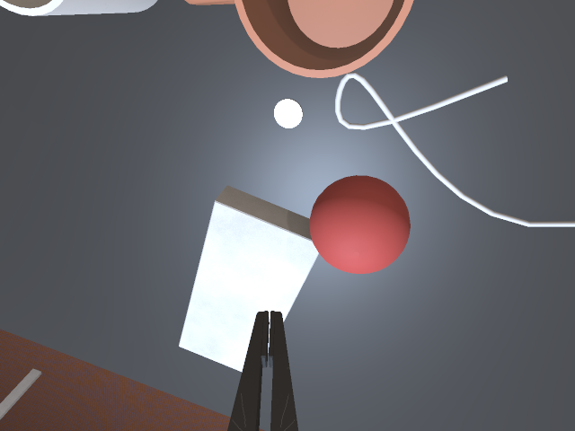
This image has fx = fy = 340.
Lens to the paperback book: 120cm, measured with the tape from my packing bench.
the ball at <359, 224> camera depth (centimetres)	20.1
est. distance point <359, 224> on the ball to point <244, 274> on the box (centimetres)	12.5
